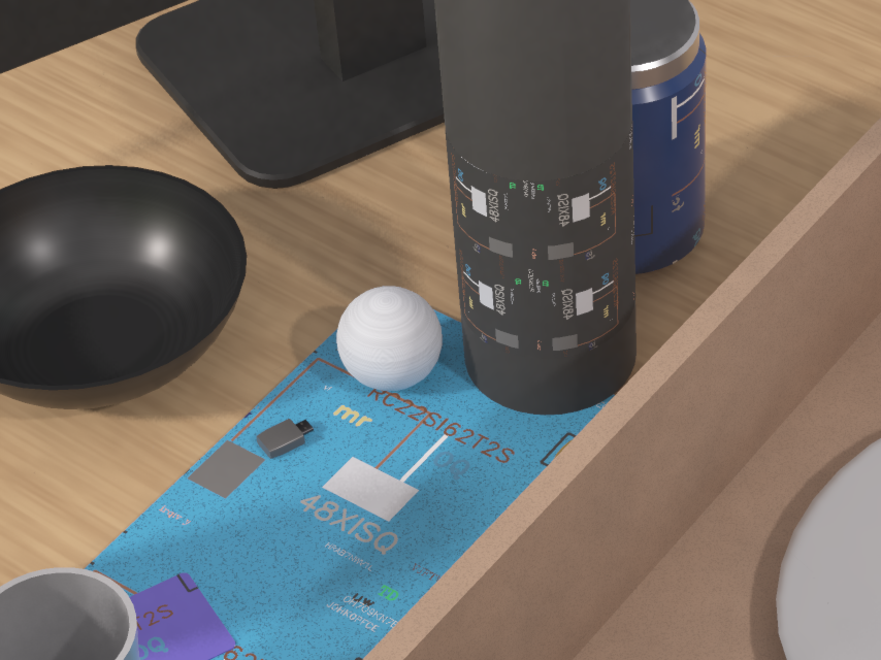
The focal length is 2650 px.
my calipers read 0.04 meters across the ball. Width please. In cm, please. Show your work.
True size = 4.0 cm (your figure)
No estimate is needed, so the answer is 4.0 cm.
